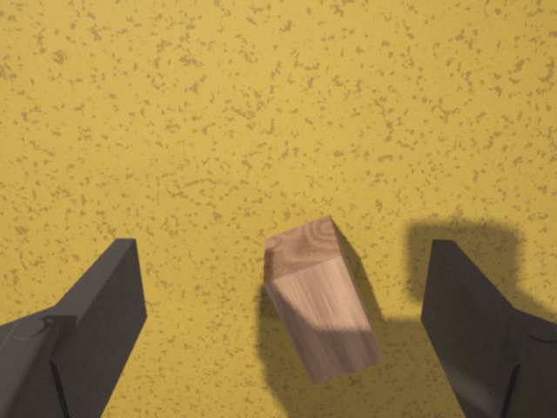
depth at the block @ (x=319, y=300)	19cm
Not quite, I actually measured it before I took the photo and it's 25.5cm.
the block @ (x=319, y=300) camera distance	25.5cm
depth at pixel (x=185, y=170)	28.4cm
